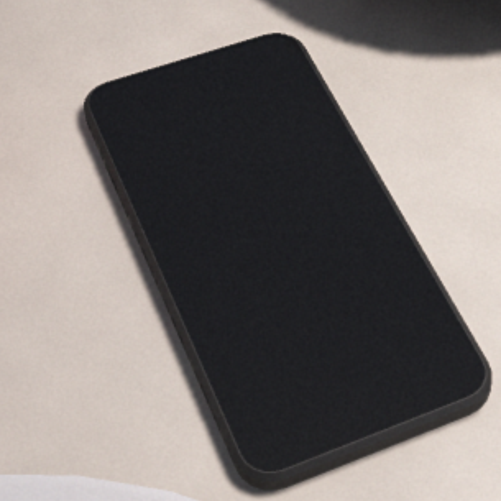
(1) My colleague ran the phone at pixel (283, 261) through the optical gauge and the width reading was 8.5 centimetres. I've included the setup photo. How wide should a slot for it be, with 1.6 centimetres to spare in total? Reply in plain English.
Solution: That would be 10.1 centimetres.
